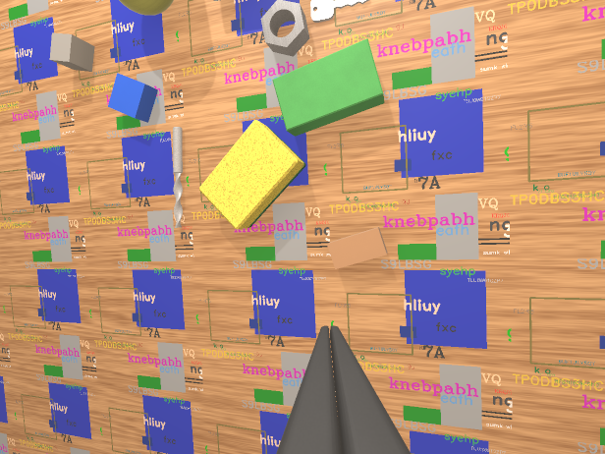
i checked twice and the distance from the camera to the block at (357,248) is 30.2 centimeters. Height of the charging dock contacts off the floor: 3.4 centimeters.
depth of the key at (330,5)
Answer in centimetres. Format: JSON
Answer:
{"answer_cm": 30.8}
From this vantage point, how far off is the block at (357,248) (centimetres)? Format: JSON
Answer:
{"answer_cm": 30.2}
